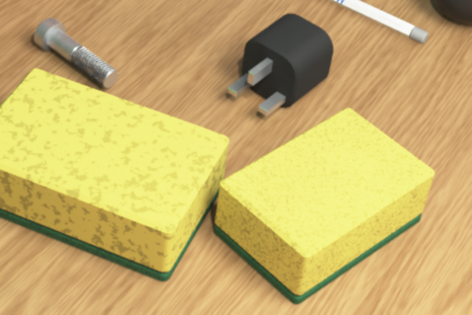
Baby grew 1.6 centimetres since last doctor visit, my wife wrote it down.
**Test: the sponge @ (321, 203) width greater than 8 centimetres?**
No

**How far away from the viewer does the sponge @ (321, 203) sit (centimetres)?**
58.9

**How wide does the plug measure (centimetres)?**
5.4

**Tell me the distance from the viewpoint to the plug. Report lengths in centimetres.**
67.4

